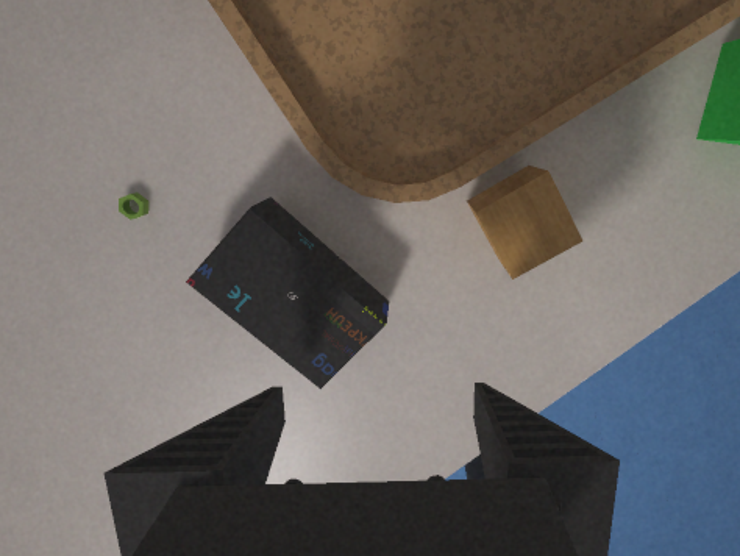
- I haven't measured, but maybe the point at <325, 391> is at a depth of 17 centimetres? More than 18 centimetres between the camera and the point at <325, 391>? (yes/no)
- yes
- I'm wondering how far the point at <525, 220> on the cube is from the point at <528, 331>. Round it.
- 7 centimetres
